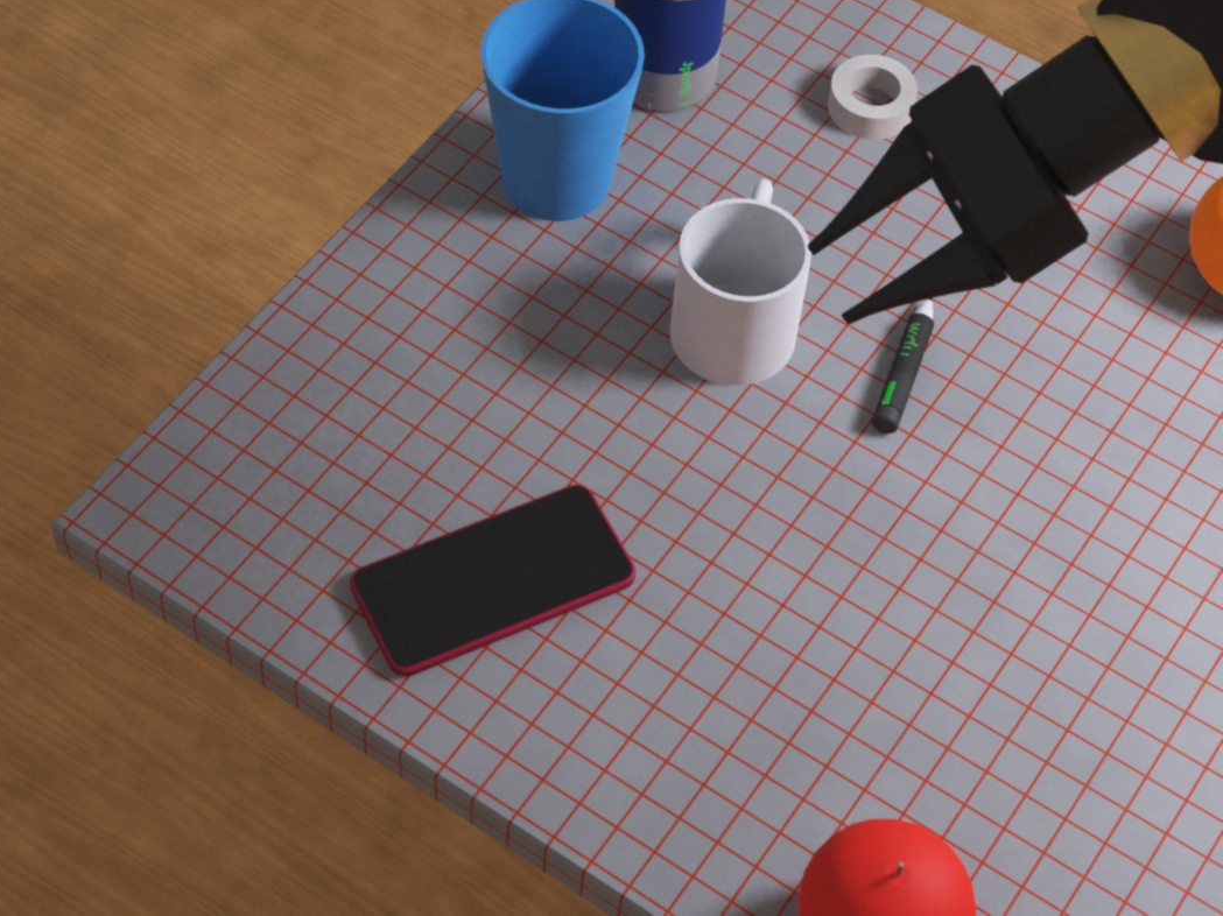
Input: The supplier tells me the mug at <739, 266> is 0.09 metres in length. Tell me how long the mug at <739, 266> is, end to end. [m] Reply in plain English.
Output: That's given as 0.09 metres.
